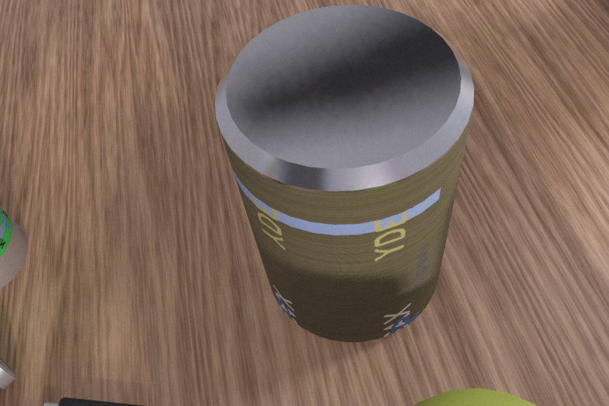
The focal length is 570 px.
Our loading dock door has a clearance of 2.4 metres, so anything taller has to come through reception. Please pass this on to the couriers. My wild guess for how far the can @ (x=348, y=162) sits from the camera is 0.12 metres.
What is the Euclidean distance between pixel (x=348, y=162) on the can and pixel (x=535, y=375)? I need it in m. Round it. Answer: approx. 0.13 metres
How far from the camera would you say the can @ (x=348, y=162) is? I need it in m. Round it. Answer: approx. 0.14 metres
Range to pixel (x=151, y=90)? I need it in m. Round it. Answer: approx. 0.33 metres
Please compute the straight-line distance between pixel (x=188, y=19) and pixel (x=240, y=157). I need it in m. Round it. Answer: approx. 0.24 metres
